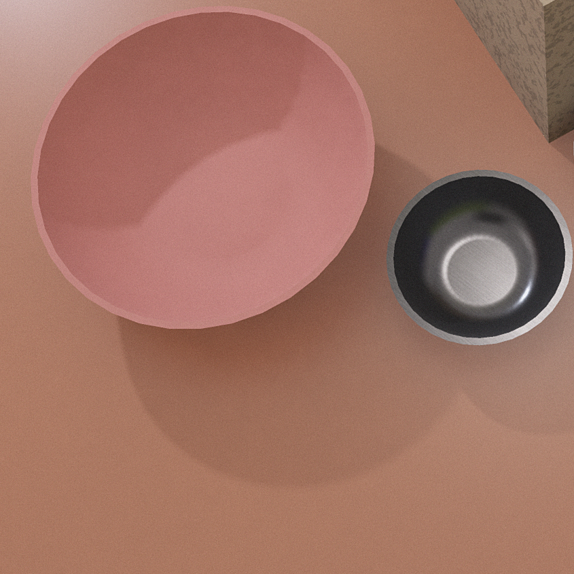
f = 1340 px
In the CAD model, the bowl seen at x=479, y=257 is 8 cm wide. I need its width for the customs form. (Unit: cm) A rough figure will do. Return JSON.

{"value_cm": 8}

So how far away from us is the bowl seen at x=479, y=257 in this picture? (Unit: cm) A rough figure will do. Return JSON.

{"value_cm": 60}

